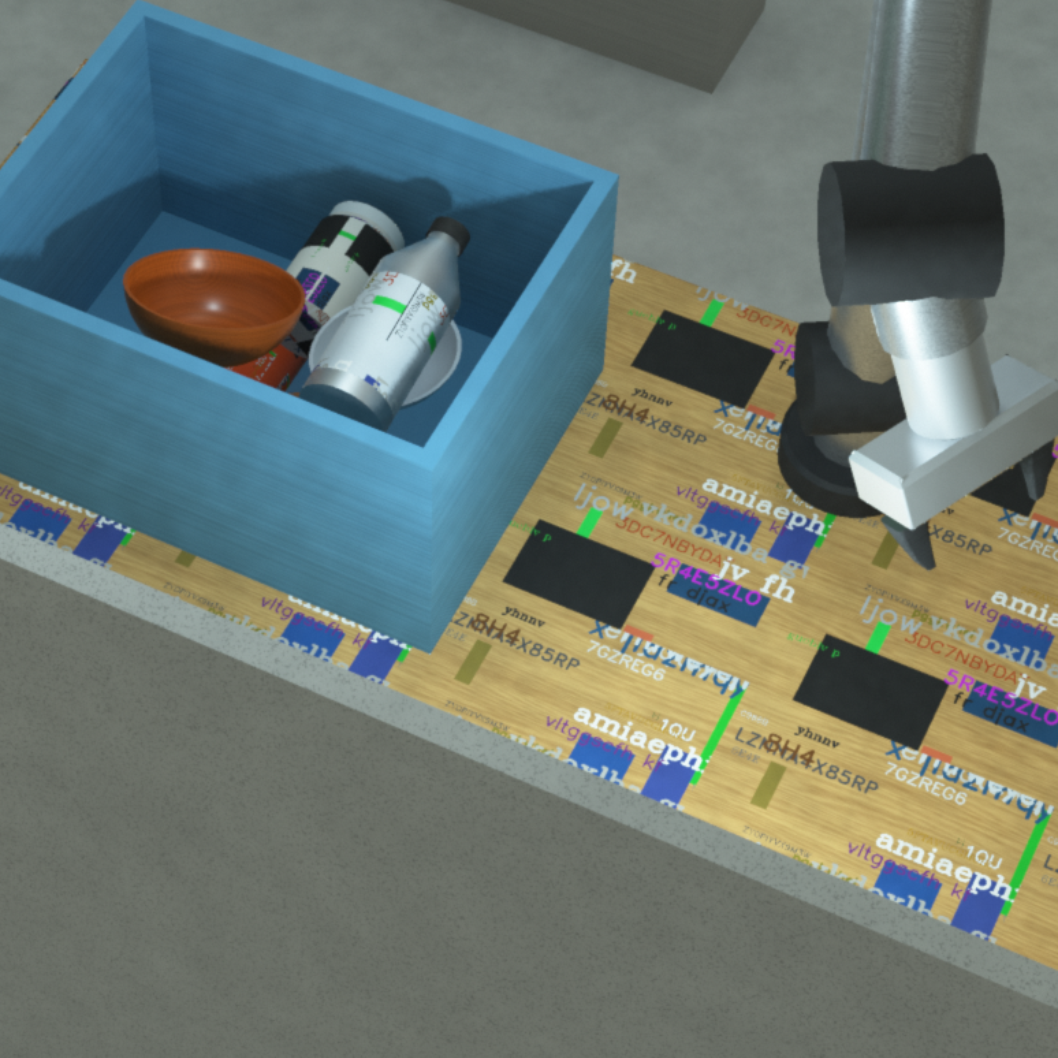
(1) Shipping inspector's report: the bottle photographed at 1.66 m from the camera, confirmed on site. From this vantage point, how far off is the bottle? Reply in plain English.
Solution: That's 1.66 m.
